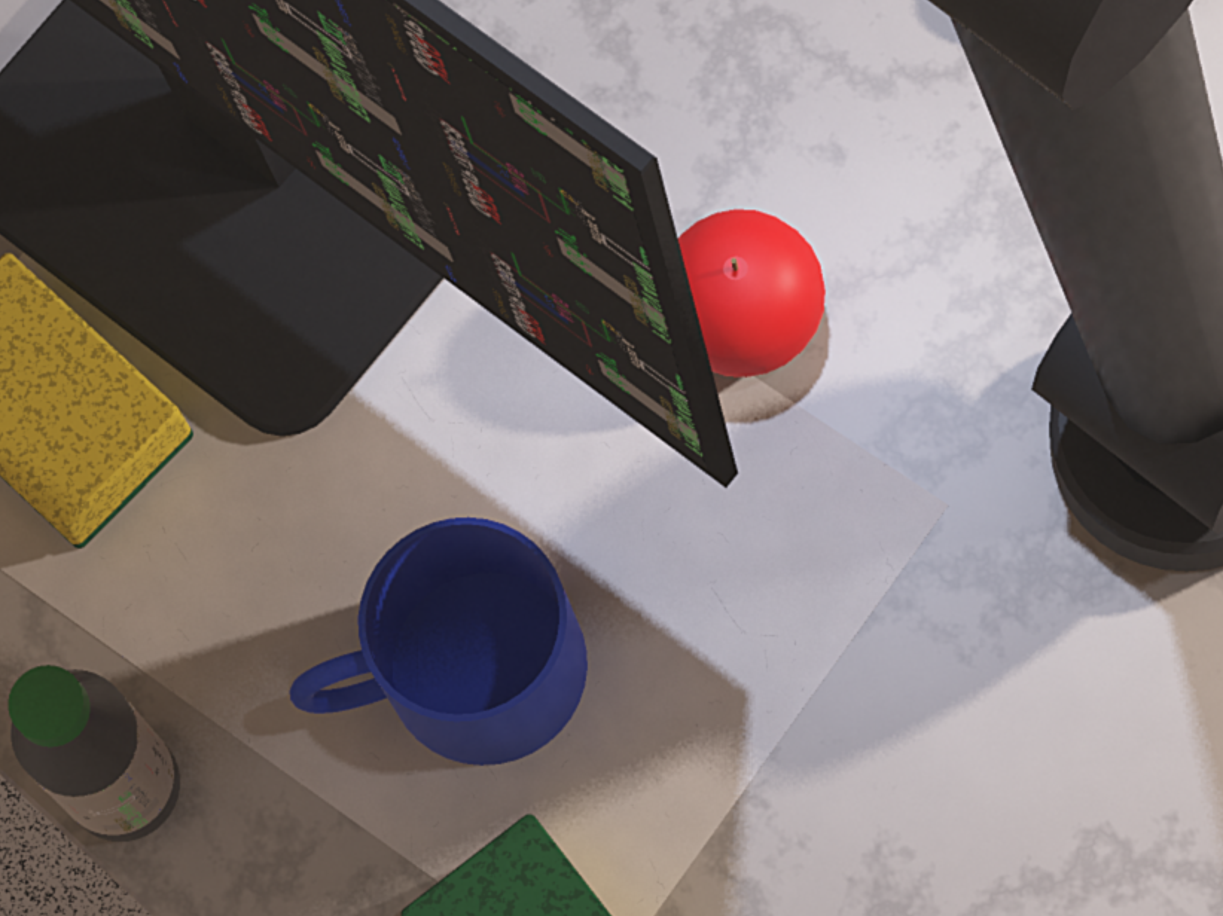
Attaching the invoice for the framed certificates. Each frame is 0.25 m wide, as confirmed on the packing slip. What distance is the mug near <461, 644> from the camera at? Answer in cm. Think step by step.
Physical size ≈ 10.0 cm
Edges: (361, 603), (585, 677)
Apparent size = sqrt((585 - 361)^2 + (677 - 603)^2) = 236 px
Focal length ≈ 4520 px
Distance from the camera = focal length * physical size / apparent size = 4520 * 10.0 / 236 = 191.5 cm
